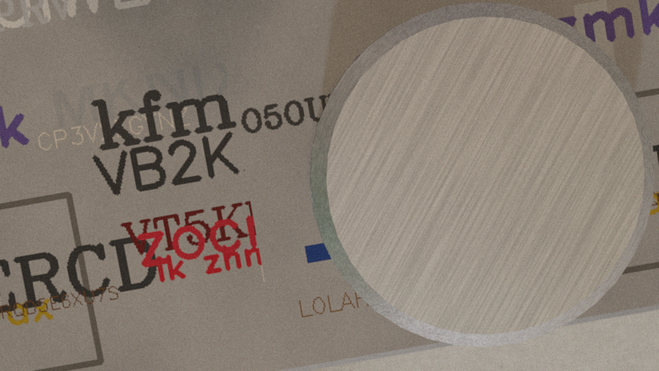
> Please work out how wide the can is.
0.084 m
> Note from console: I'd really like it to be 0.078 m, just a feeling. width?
0.084 m
